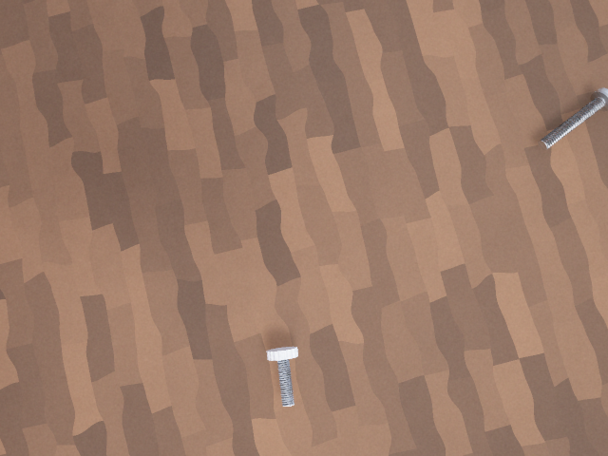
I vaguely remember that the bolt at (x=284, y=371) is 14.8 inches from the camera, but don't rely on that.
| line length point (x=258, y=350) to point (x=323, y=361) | 1.2 inches |
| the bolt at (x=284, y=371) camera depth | 8.8 inches |
